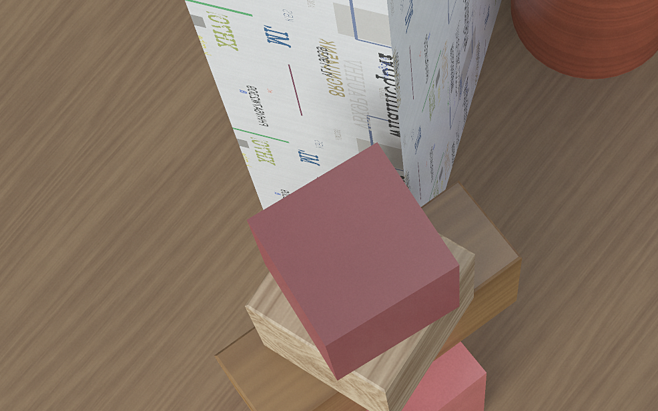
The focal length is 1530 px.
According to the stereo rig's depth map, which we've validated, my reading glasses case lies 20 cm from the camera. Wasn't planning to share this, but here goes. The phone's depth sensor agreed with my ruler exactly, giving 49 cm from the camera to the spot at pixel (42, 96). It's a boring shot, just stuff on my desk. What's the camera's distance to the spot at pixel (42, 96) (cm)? 49 cm.
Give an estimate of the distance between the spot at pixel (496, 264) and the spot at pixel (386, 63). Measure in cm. Approximately 8 cm.
